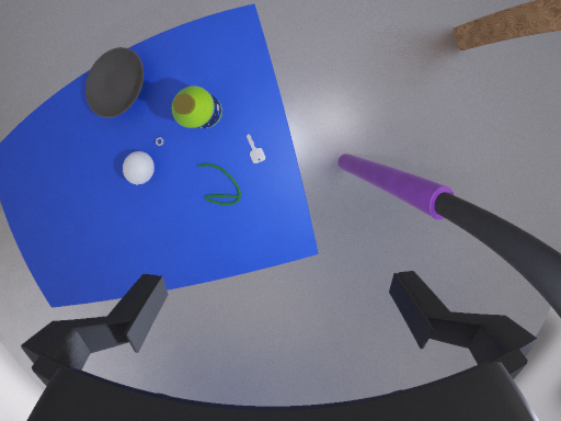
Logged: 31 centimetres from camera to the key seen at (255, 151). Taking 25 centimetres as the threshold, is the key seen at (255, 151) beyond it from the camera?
Yes
